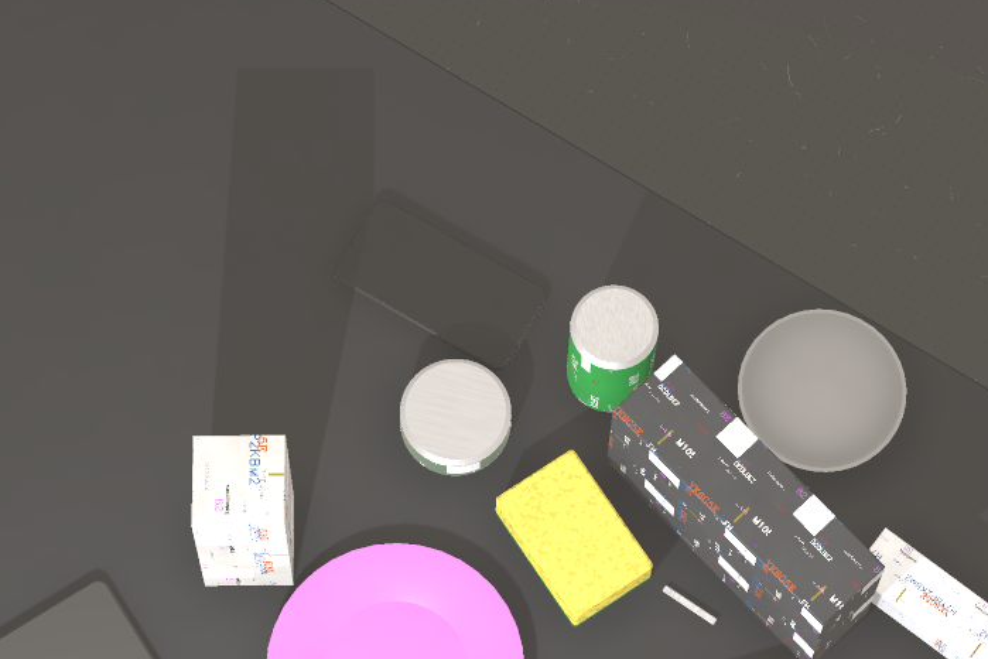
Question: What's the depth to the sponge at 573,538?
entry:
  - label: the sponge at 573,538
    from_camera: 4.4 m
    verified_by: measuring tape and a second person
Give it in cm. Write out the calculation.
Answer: Depth ≈ 440.0 cm, as given
Answer: 440.0 cm
